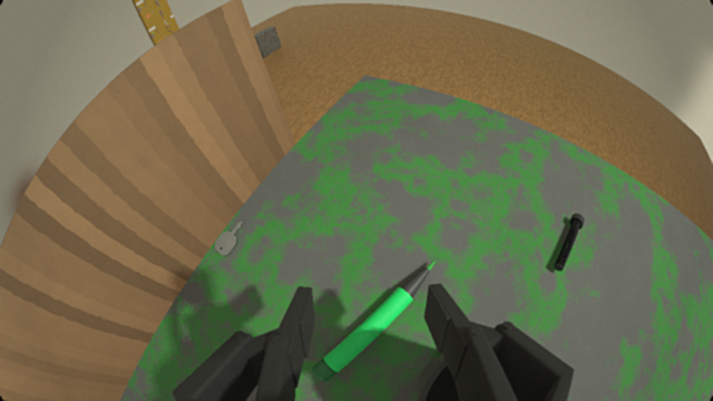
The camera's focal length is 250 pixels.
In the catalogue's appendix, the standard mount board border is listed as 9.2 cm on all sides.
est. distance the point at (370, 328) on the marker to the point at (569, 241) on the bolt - 22.6 cm.
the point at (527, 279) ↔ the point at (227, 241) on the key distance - 32.9 cm.
